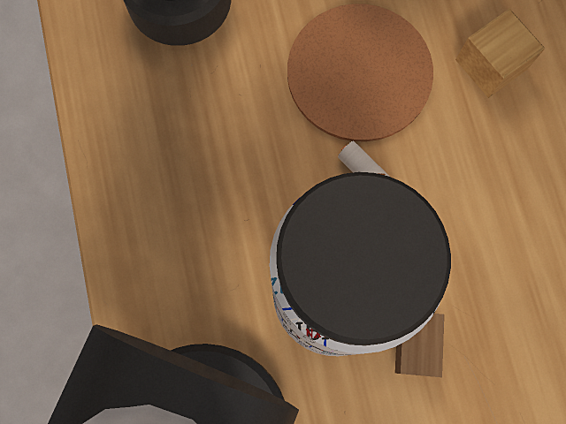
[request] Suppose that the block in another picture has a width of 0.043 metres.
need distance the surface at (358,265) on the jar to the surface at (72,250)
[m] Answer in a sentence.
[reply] The direct distance between the surface at (358,265) on the jar and the surface at (72,250) works out to 0.855 metres.
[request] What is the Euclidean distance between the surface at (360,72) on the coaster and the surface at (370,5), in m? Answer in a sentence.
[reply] A string stretched from the surface at (360,72) on the coaster to the surface at (370,5) would measure 0.048 metres.
